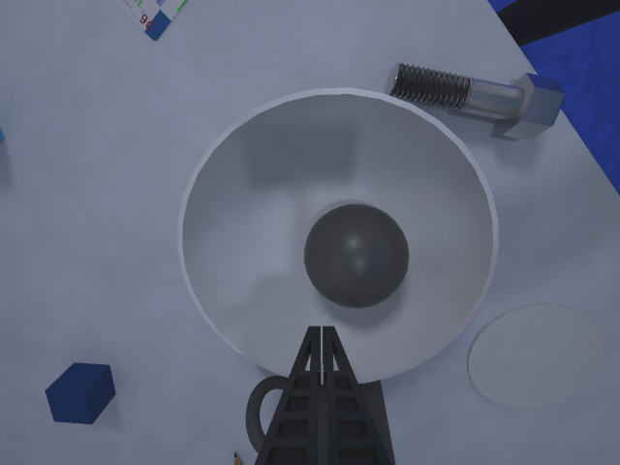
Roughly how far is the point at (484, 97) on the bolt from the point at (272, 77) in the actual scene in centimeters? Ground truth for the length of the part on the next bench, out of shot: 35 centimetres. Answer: 13
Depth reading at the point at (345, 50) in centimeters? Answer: 21
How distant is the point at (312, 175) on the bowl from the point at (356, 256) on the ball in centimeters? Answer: 8
